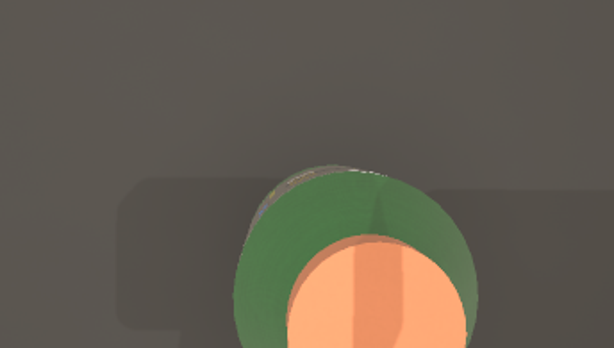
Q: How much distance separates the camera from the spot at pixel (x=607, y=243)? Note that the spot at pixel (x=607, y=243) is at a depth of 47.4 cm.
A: 47.4 cm.
